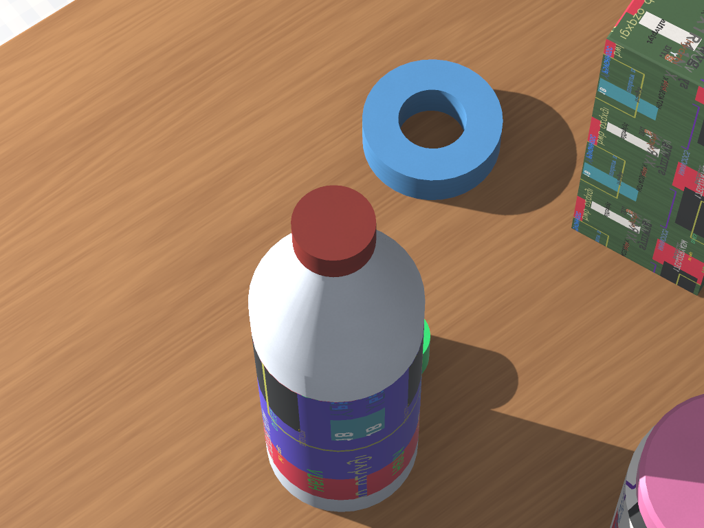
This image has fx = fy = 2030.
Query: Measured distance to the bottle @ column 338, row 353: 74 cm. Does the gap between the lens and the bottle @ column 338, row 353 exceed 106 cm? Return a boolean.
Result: false
